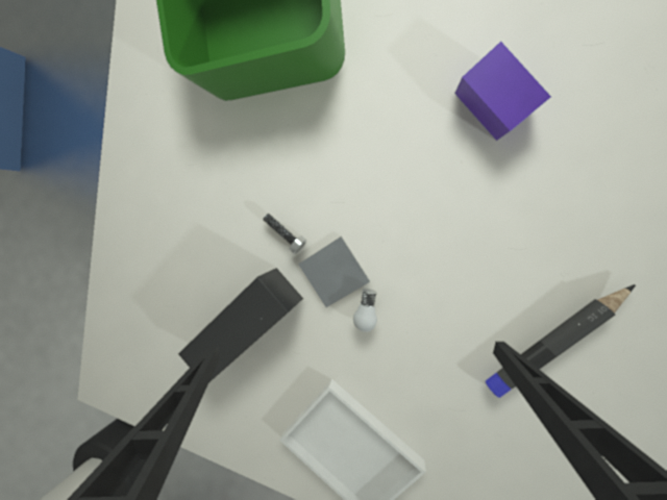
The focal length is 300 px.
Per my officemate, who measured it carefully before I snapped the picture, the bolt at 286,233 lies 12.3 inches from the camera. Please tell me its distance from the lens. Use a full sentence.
The range from the camera to the bolt at 286,233 is 12.3 inches.

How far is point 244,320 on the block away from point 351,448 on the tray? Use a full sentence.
Point 244,320 on the block and point 351,448 on the tray are 7.8 inches apart.

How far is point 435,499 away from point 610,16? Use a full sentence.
The segment joining point 435,499 and point 610,16 has a length of 19.4 inches.

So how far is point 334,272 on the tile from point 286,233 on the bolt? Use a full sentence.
Measured in 3D, the distance from point 334,272 on the tile to point 286,233 on the bolt is 2.6 inches.

